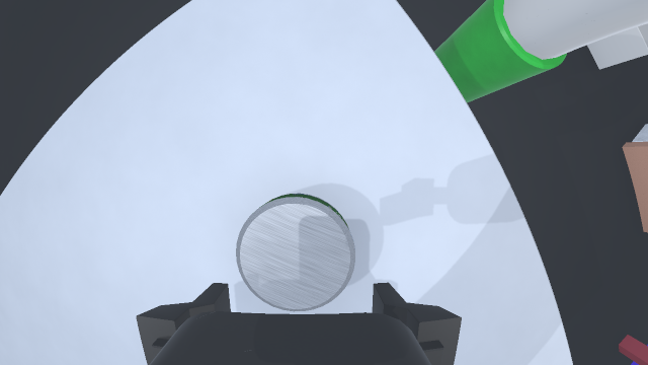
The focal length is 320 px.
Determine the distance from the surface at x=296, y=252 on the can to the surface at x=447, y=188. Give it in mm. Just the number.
131
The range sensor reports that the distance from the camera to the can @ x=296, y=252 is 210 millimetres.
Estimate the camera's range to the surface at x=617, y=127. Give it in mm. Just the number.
1024
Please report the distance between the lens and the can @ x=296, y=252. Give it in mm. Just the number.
210
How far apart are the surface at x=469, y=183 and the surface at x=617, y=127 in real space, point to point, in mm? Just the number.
1499
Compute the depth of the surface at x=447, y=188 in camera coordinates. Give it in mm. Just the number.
243
